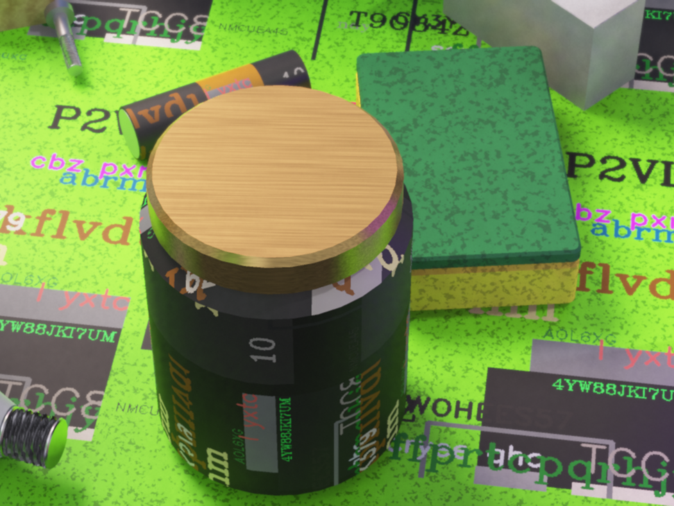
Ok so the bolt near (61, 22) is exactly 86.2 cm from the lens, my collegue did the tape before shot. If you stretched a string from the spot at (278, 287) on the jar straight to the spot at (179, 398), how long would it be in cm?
7.9 cm
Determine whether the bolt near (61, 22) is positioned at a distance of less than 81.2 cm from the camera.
no
